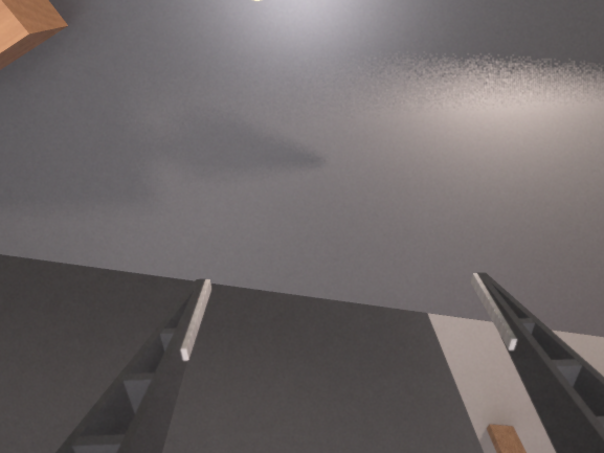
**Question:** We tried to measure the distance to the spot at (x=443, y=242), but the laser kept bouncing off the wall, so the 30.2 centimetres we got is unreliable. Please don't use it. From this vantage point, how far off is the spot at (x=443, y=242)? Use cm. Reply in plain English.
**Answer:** 23.9 cm.

